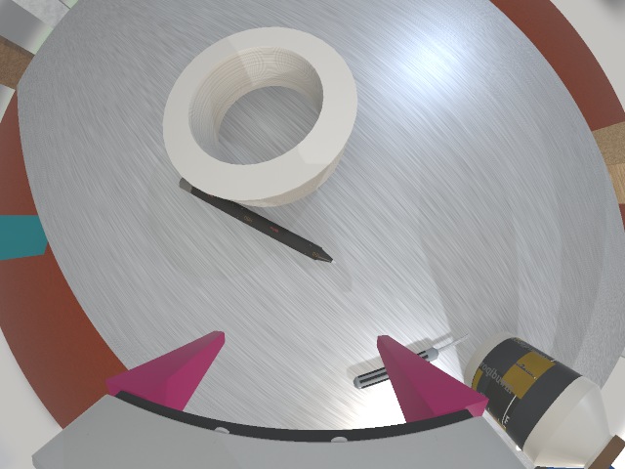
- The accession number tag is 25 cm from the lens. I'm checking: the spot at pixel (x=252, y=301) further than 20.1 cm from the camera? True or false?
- False.
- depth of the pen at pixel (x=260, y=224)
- 15.3 cm.
